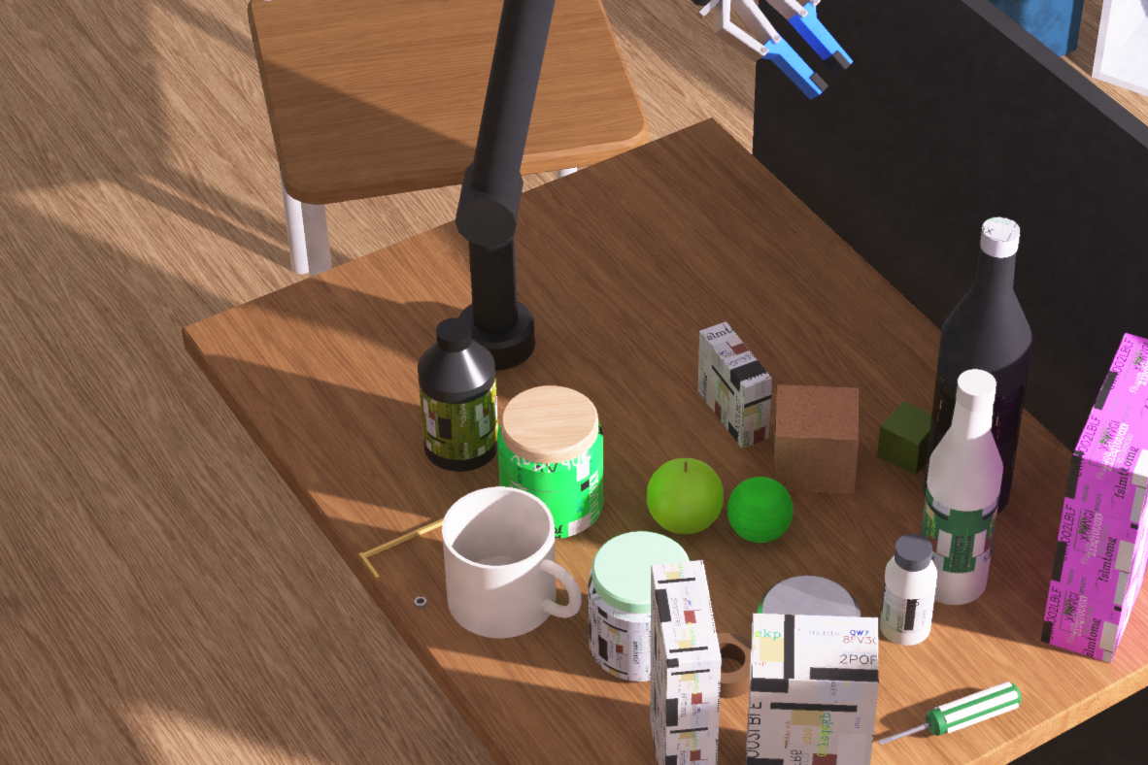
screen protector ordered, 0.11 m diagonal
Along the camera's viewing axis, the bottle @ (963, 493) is 2.02 m out.
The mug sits 2.13 m from the camera.
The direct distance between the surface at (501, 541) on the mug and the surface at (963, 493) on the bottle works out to 0.4 m.
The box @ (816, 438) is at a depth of 2.16 m.
